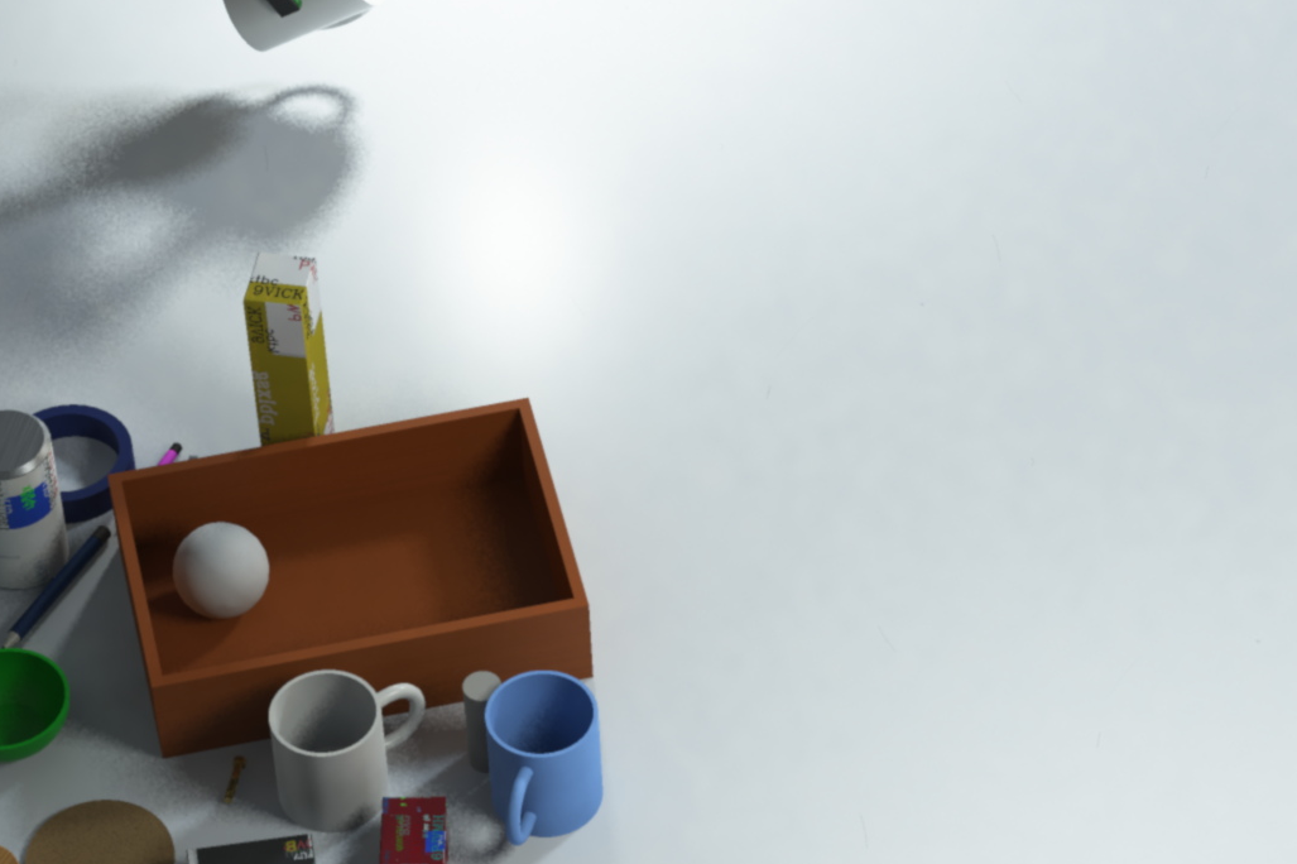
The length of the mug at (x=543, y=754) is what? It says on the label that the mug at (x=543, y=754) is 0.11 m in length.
It's 0.11 m long.
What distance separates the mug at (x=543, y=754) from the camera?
3.36 m.
